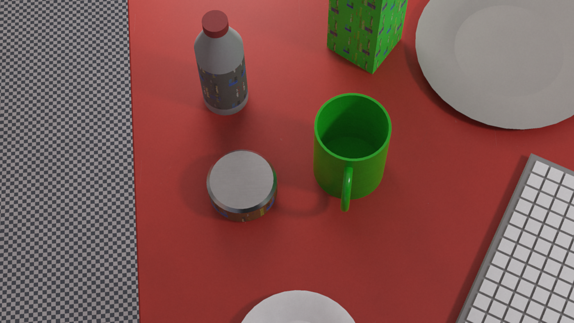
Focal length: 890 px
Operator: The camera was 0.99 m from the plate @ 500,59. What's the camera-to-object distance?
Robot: From what you told me, 0.99 m.
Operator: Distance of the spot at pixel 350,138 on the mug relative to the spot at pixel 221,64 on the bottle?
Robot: Straight line: 0.166 m.
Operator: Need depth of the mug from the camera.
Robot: The camera is 0.949 m from the mug.
